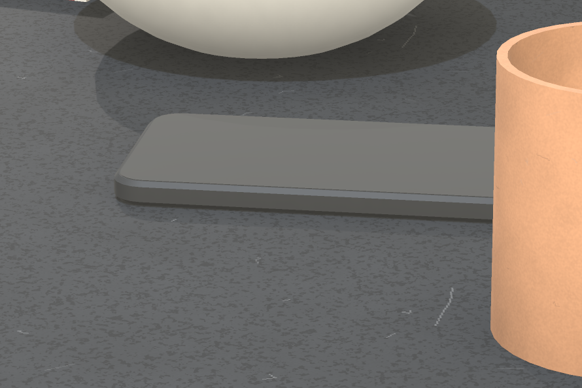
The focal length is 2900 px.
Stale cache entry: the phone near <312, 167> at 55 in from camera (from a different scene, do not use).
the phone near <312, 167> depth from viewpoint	36 in
